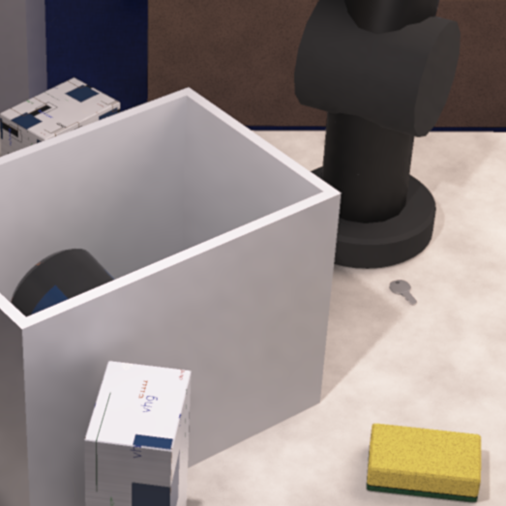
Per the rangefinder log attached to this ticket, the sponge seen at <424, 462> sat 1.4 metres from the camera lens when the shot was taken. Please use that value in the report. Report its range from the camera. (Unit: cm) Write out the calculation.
Distance ≈ 140.0 cm, as given
No estimate is needed, so the answer is 140.0 cm.
